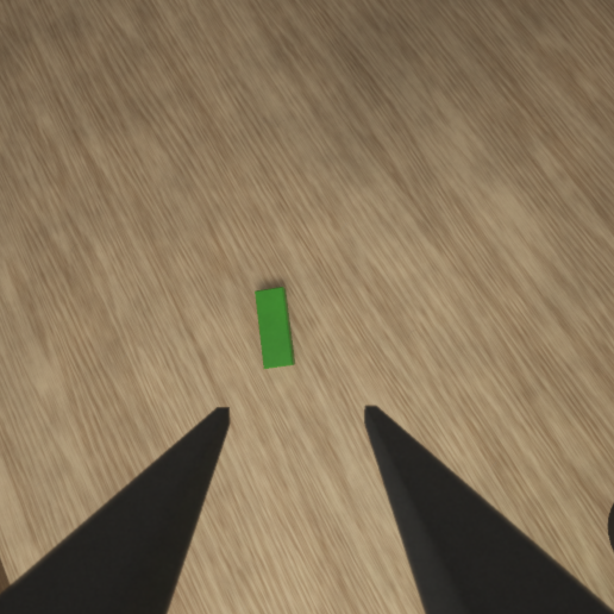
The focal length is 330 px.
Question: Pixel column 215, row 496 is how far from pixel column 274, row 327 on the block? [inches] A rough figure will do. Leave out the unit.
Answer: 7

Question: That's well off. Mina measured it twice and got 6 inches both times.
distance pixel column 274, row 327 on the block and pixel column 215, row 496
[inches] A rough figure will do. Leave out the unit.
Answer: 6

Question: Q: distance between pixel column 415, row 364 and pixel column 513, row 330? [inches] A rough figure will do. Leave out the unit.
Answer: 3

